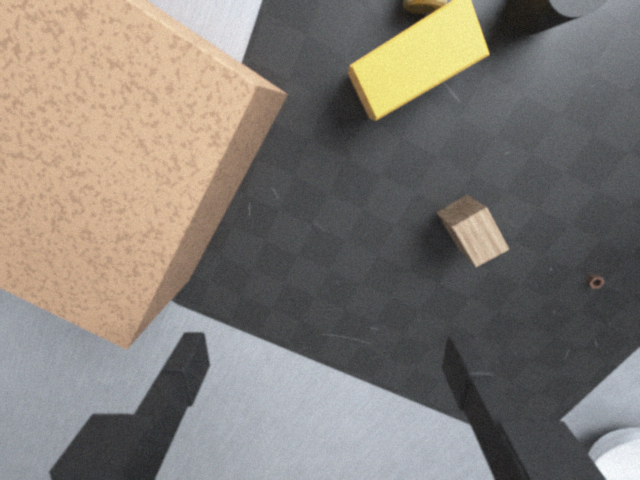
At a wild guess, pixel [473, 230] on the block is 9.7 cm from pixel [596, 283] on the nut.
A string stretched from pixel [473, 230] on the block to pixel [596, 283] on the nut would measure 13.8 cm.
